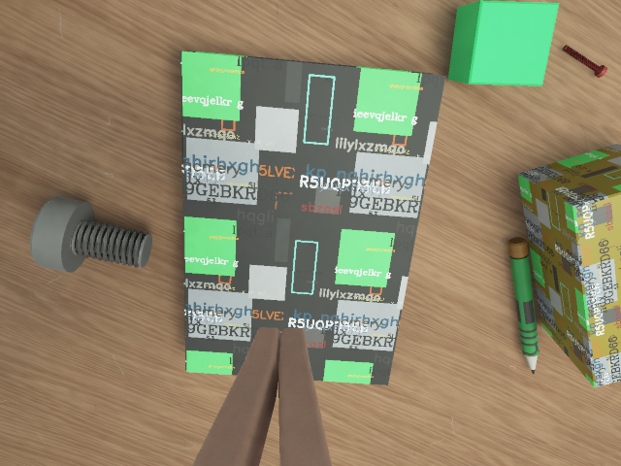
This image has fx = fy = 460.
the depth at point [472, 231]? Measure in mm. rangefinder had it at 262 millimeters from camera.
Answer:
262 millimeters
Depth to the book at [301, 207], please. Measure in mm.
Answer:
231 millimeters
